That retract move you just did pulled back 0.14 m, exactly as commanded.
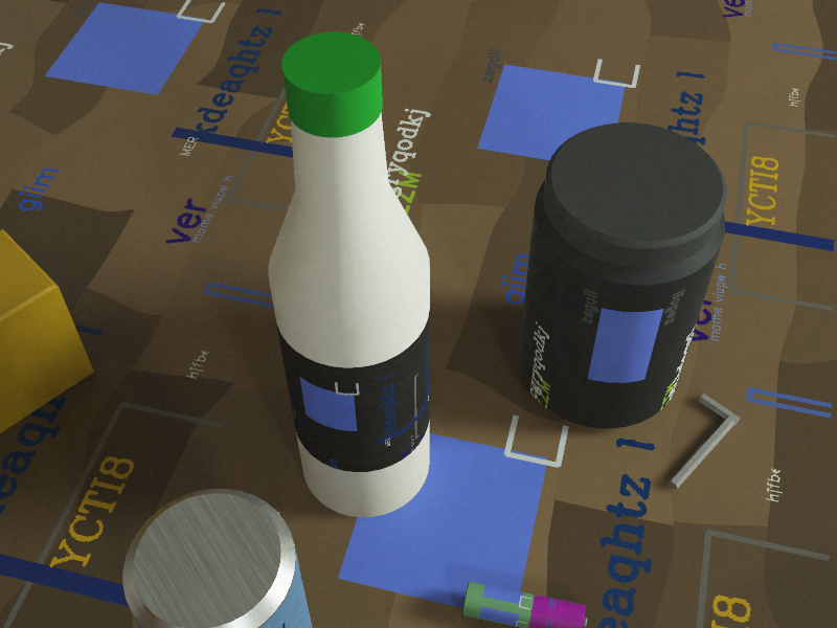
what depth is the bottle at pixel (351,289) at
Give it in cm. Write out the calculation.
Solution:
True span: about 5.8 cm
Edges: (268, 274), (429, 274)
Apparent span = 429 - 268 = 161 px
Focal length: about 1060 px
Depth = focal length * true span / apparent span = 1060 * 5.8 / 161 = 38.2 cm
